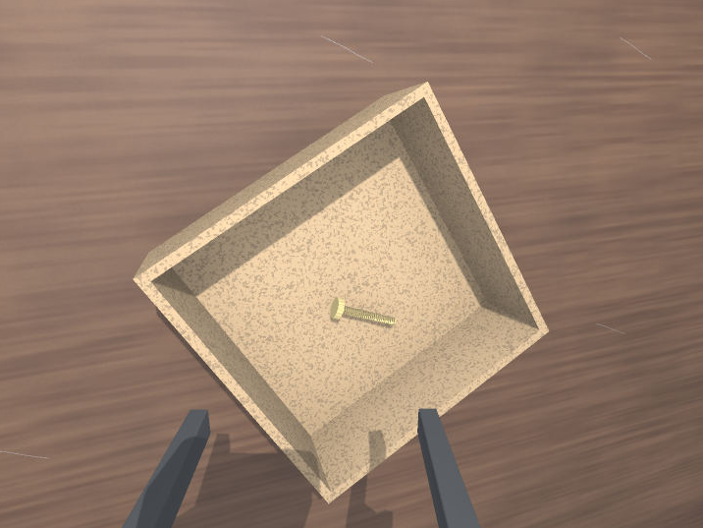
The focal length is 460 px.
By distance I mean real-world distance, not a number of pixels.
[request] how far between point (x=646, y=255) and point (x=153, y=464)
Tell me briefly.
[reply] It's about 13.8 in.
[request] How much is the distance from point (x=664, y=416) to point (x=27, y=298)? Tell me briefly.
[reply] I'd say 17.8 in.
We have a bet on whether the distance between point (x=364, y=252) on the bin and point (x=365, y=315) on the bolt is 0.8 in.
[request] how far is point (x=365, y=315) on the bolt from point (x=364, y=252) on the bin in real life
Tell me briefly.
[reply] Estimated: 1.4 in.
